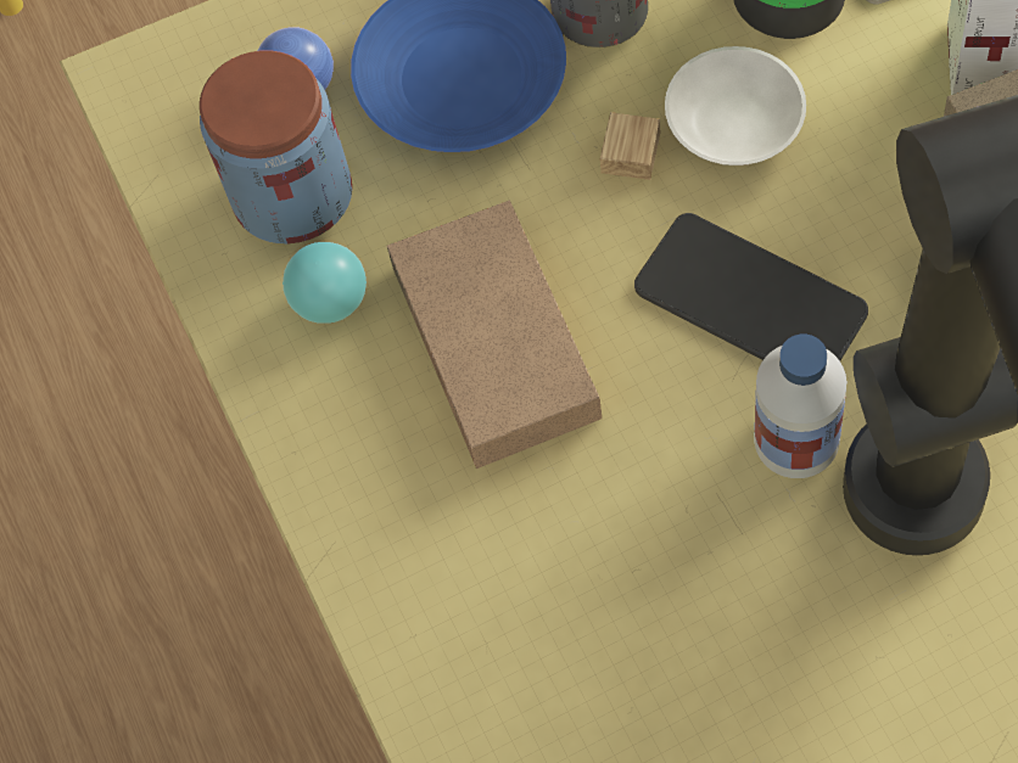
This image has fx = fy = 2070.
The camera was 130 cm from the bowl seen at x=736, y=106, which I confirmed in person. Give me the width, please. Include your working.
Distance = 130.0 cm (given)
Edge pixels: (665, 105), (805, 105)
Size in the image = 805 - 665 = 140 px
Physical size = distance * size in the image / focal length = 130.0 * 140 / 2070 = 8.8 cm
